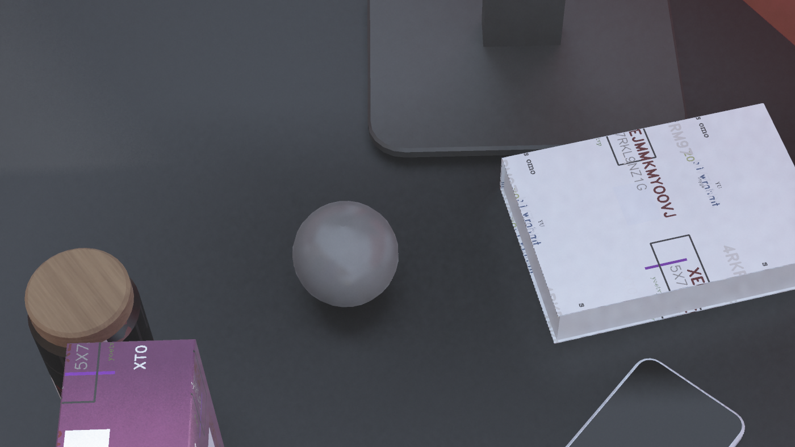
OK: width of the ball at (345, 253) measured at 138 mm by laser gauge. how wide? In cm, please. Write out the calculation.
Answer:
Actual size ≈ 13.8 cm (as stated)
No estimate is needed, so the answer is 13.8 cm.
